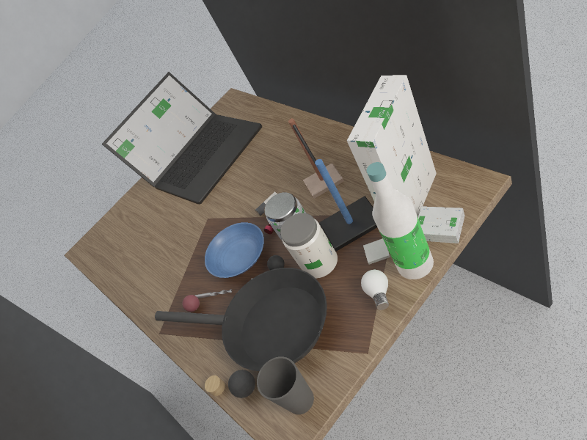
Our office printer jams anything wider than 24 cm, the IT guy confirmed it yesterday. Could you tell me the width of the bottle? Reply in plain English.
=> Probably around 7 cm.
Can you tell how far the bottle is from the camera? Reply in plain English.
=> 99 cm.
